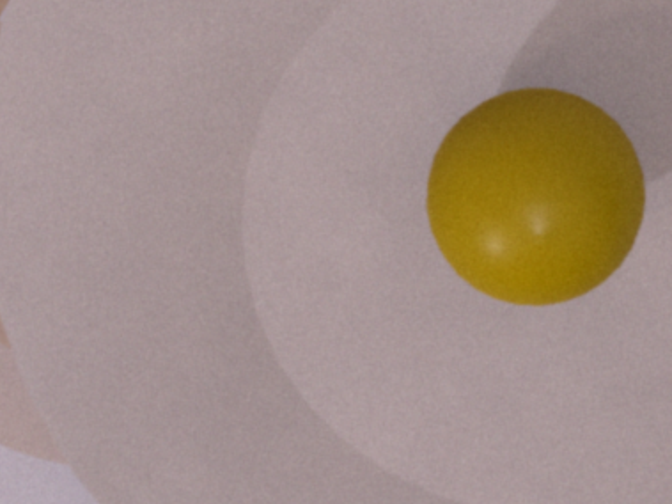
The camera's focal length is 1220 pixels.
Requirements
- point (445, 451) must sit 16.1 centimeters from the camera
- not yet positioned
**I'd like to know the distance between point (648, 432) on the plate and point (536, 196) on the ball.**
Around 8.4 centimeters, point to point.

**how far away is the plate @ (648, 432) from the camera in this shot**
I'd estimate 26.2 centimeters.

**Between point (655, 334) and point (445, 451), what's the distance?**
It's about 5.3 centimeters.

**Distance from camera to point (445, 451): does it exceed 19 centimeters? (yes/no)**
yes

